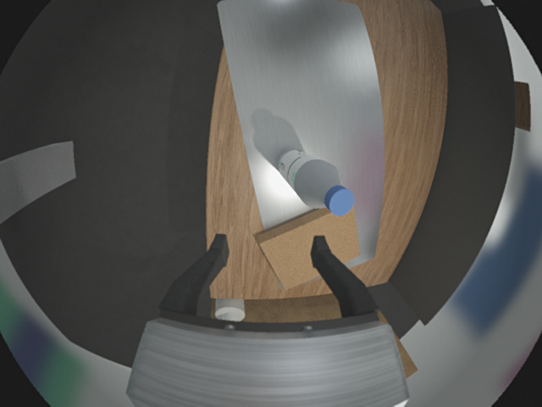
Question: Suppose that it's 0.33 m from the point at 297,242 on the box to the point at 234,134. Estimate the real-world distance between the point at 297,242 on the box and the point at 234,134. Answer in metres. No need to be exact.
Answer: 0.33 m

